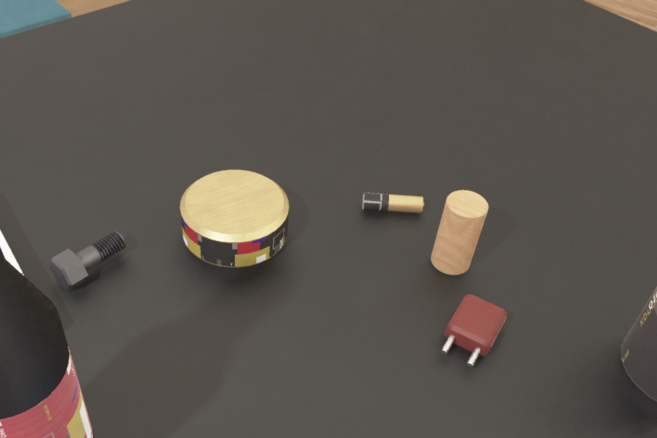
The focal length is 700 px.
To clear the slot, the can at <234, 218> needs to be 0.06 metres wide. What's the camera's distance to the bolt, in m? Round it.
0.51 metres.
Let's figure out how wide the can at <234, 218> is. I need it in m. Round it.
0.08 metres.
